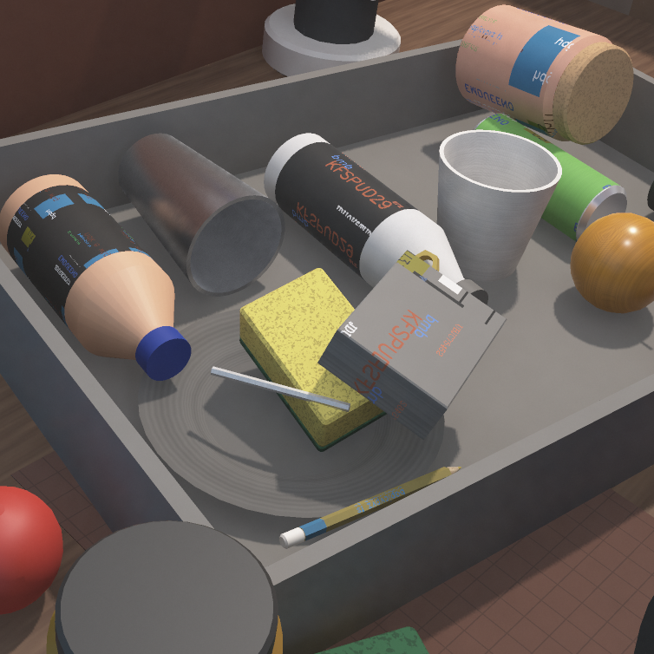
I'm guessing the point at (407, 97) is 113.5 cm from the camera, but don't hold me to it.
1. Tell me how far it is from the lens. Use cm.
93
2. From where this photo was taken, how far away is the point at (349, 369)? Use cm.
57.9
